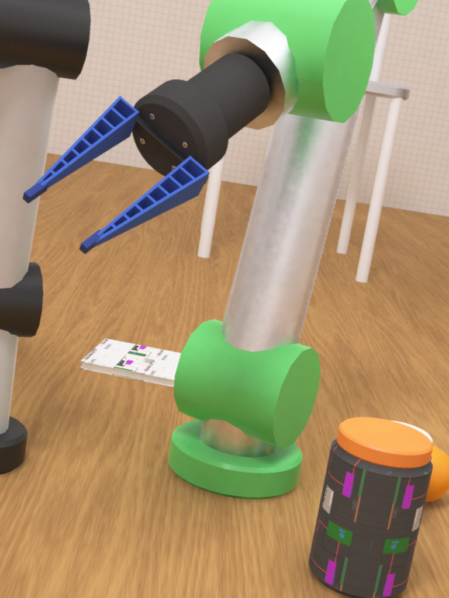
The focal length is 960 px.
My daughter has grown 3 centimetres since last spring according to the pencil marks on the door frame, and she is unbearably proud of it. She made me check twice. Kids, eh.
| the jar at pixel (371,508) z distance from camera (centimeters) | 80.3 |
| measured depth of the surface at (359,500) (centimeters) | 80.5 |
